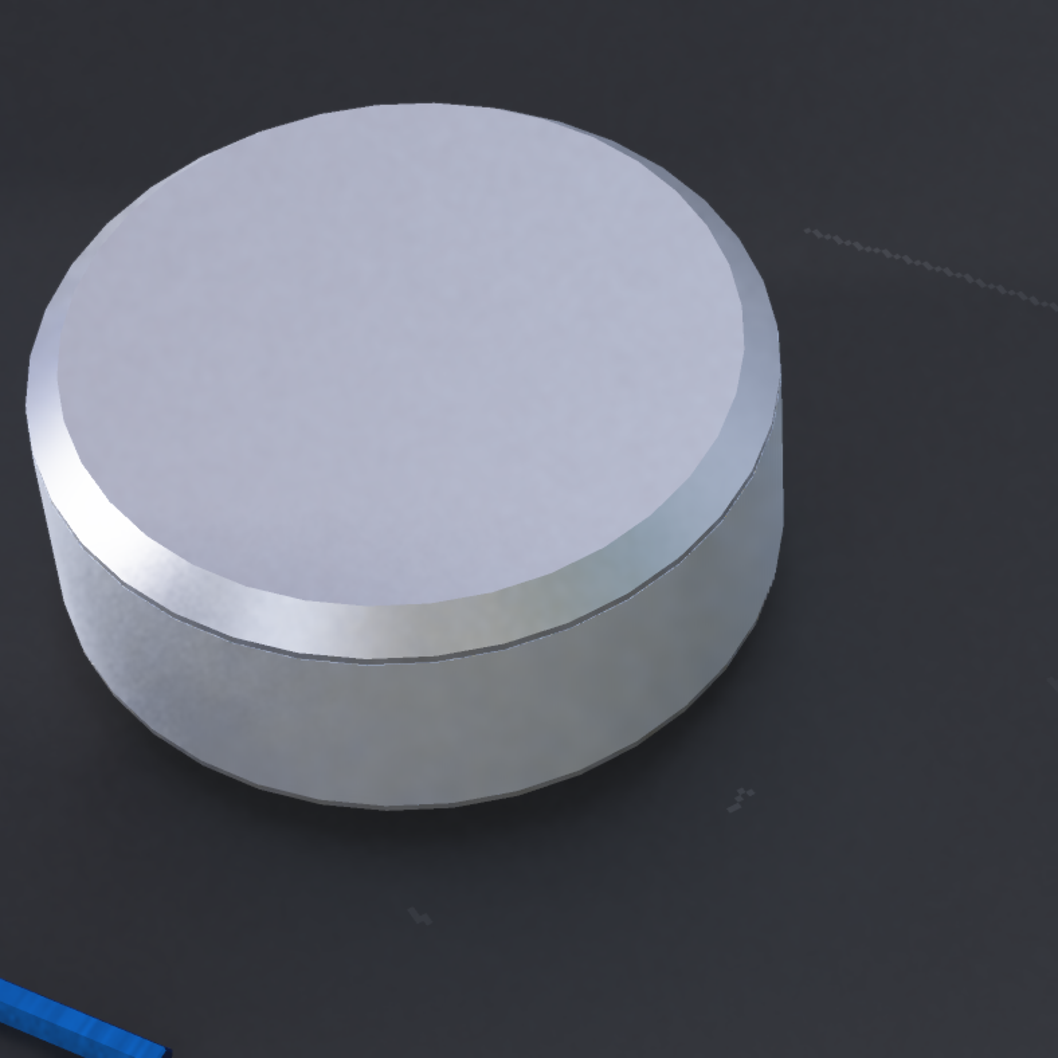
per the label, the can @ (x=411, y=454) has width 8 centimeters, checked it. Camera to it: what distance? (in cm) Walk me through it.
Physical size ≈ 8.0 cm (from the question)
Edge pixels: (37, 473), (781, 439)
Size in pixels = √((781 − 37)² + (473 − 439)²) = 745 px
Focal length ≈ 4270 px
Depth = focal length × physical size ÷ size in pixels = 4270 × 8.0 ÷ 745 = 45.9 cm
